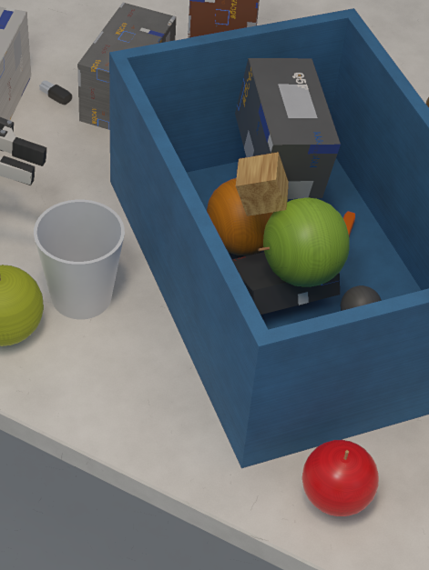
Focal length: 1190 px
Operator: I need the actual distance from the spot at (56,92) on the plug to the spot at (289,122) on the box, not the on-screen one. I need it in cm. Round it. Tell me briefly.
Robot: Straight line: 34 cm.
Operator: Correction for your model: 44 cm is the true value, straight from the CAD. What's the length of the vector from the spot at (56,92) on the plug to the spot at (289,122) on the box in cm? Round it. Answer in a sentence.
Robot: I get 44 cm.
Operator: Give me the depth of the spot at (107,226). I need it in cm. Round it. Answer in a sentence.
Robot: The depth is 145 cm.
